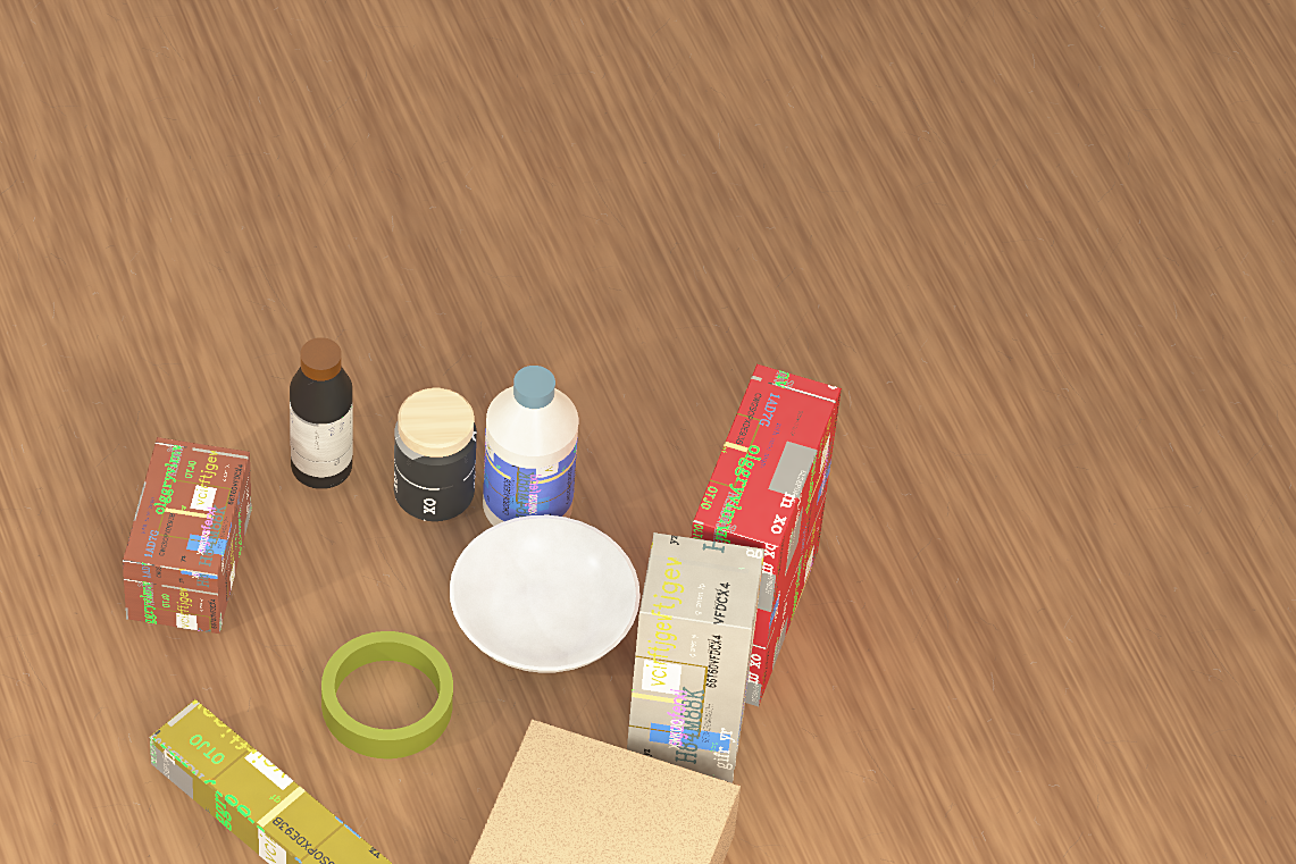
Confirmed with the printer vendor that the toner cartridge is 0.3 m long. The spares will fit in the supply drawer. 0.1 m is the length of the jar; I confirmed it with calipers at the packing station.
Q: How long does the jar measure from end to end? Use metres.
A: It's 0.1 m long.
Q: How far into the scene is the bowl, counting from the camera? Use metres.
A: The camera is 3.2 m from the bowl.
